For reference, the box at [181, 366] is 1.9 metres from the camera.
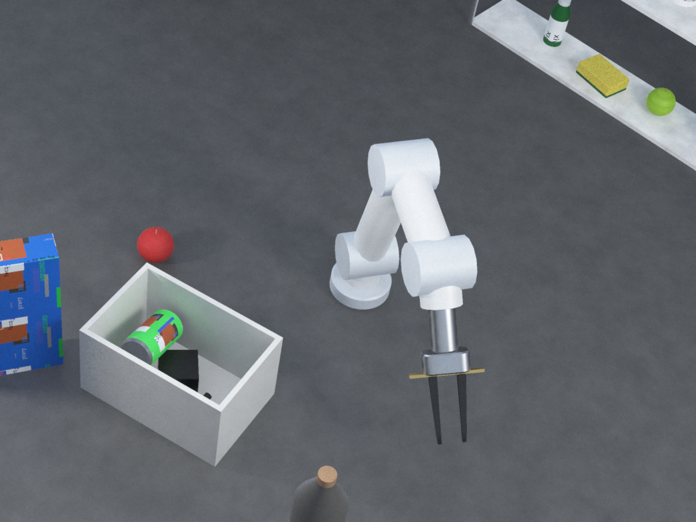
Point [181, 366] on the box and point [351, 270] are 0.3 metres apart.
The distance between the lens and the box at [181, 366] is 1.9 metres.
